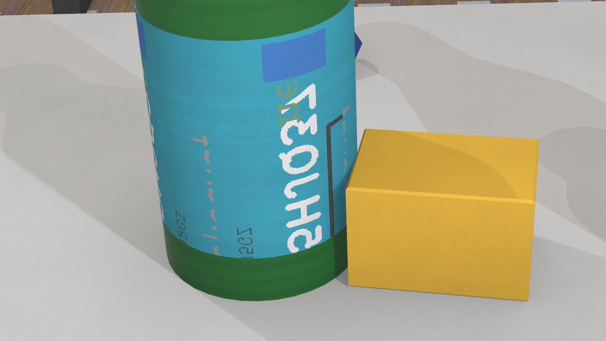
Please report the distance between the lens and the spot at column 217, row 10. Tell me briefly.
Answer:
Depth: 297 mm.
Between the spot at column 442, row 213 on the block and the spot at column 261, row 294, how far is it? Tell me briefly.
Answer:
Around 57 mm, point to point.
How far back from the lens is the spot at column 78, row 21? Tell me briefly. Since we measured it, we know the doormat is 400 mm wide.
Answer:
About 511 mm.
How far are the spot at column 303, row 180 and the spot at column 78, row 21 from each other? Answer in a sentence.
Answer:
It's about 217 mm.
